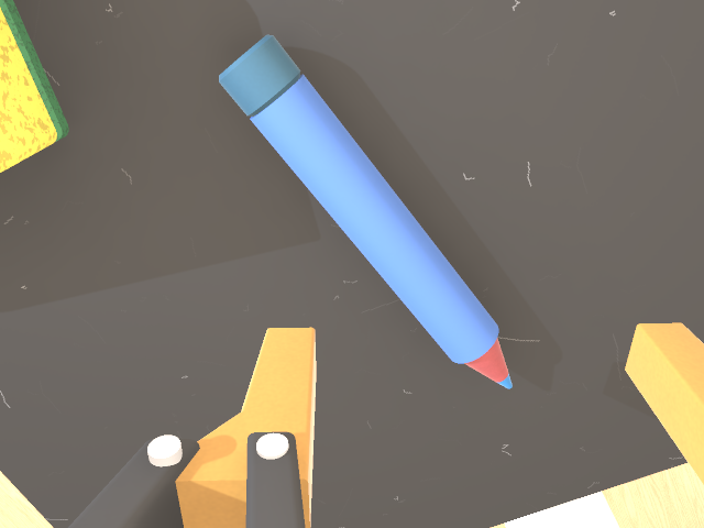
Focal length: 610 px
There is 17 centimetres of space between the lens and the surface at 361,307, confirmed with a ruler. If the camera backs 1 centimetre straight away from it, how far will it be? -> It works out to 18 centimetres.
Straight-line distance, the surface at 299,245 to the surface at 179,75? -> 5.1 centimetres
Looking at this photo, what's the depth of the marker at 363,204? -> 14.1 centimetres.
